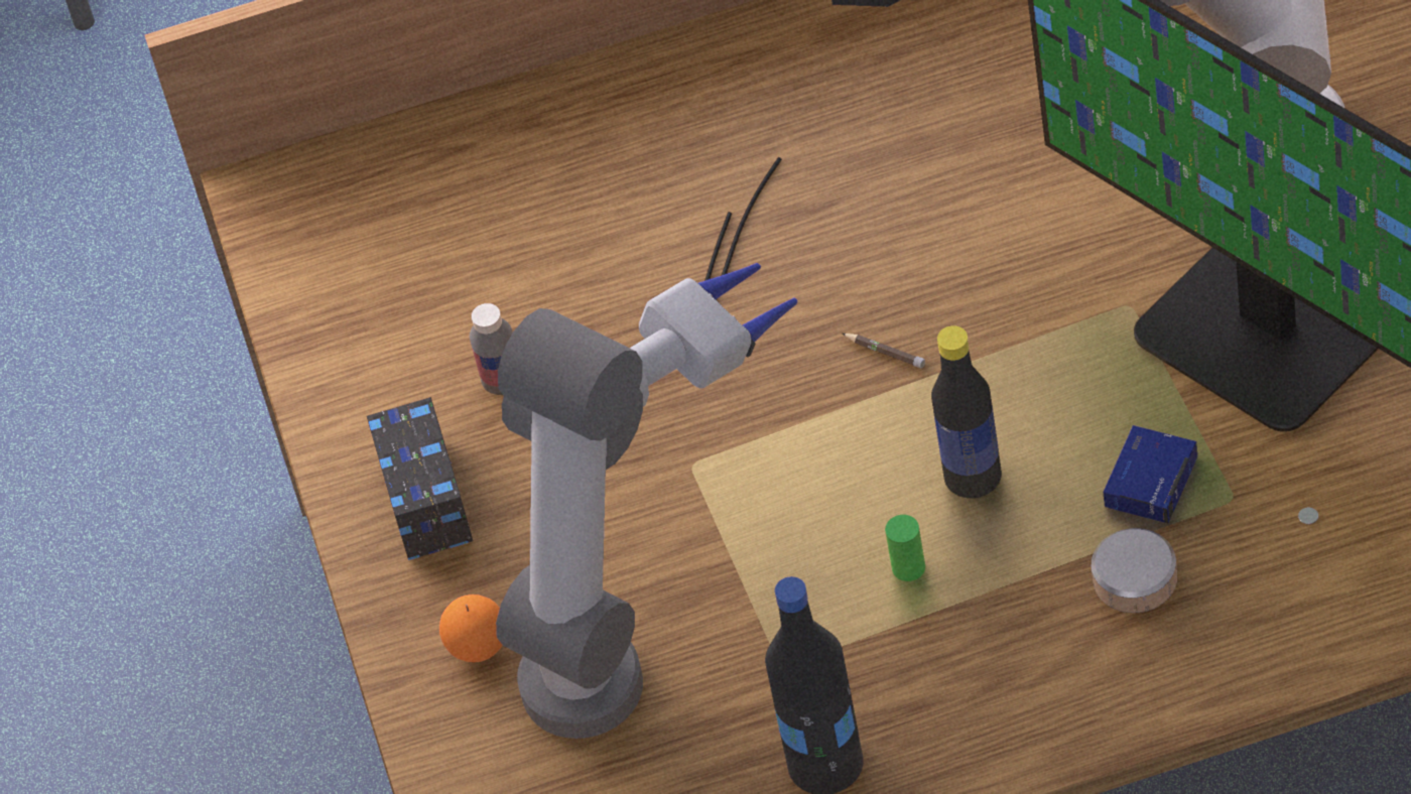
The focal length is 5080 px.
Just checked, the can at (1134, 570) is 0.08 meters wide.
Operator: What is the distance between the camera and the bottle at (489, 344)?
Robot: 5.02 meters.
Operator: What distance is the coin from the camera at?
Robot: 4.86 meters.
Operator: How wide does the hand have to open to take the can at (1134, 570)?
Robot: 0.08 meters.
